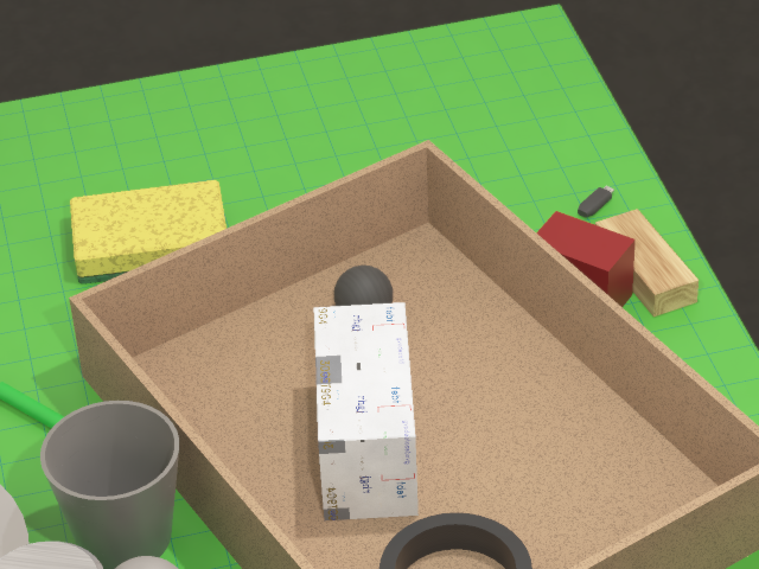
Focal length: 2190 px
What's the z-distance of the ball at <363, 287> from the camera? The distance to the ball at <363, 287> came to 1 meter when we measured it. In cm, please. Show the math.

Depth ≈ 100.0 cm (given)
So the depth is 100.0 cm.
